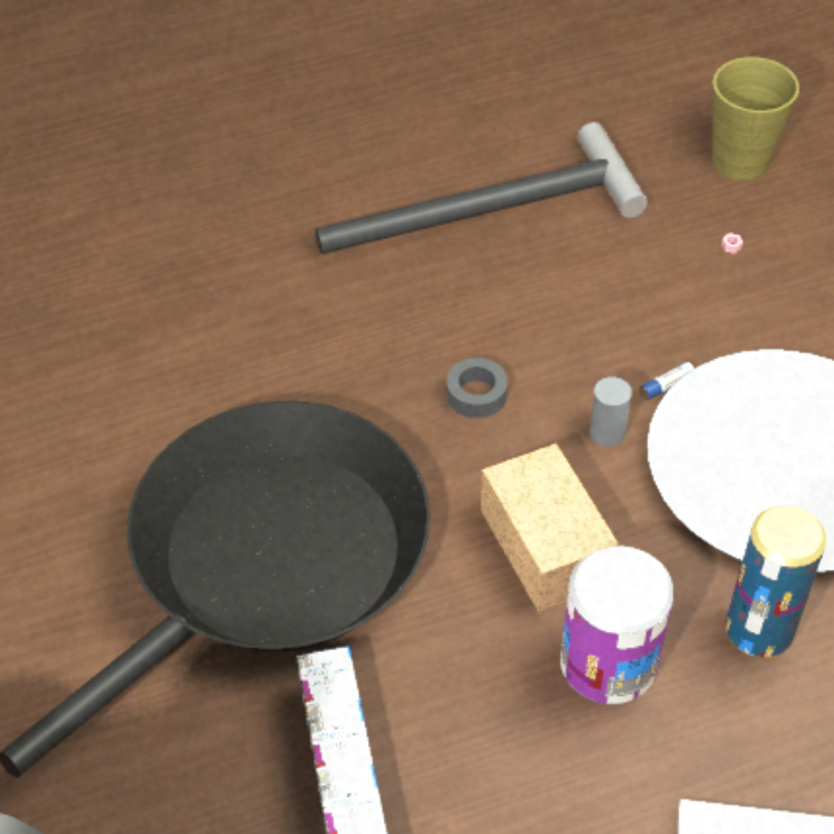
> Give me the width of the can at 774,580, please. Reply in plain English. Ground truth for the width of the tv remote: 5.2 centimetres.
Width-wise, the can at 774,580 comes in at 5.2 centimetres.
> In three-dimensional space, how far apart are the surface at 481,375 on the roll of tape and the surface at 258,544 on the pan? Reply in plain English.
Going straight from the surface at 481,375 on the roll of tape to the surface at 258,544 on the pan covers 25.4 centimetres.
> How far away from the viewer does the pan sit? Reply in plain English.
The range from the camera to the pan is 129 centimetres.
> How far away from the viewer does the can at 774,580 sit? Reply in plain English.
The distance between the lens and the can at 774,580 is 113.3 centimetres.
